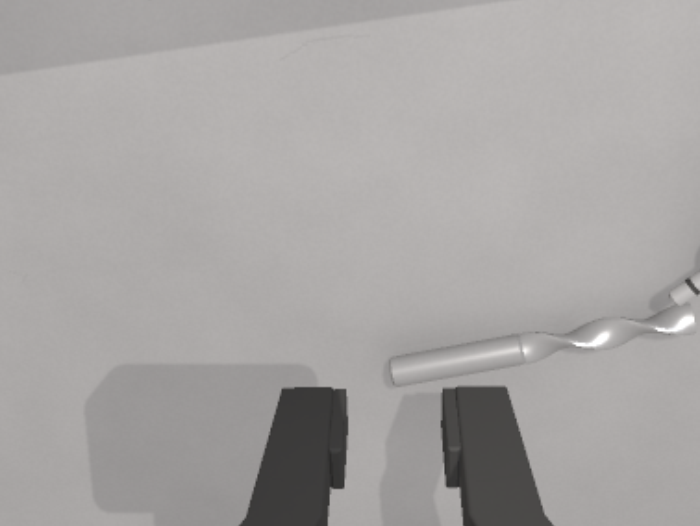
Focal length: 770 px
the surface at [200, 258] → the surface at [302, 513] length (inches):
2.3
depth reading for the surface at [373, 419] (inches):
6.8
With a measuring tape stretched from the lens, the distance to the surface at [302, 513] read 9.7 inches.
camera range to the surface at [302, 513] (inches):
9.7
